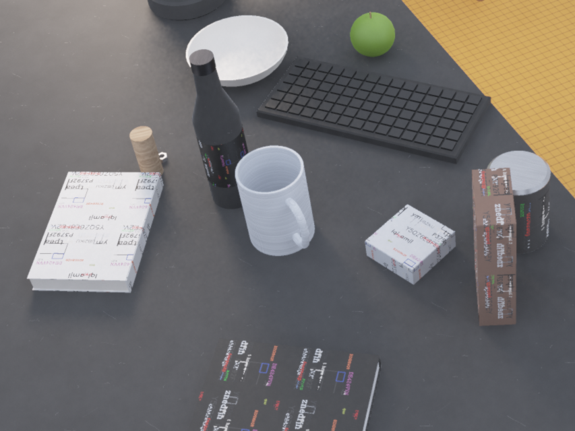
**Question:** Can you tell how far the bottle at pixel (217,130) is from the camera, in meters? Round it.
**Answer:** 1.4 m

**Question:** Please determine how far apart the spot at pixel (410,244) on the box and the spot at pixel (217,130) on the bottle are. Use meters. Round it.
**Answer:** 0.3 m

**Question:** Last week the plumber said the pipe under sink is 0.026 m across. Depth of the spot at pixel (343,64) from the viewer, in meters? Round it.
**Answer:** 1.7 m

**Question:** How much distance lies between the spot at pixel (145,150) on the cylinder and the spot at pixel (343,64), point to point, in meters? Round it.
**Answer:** 0.3 m

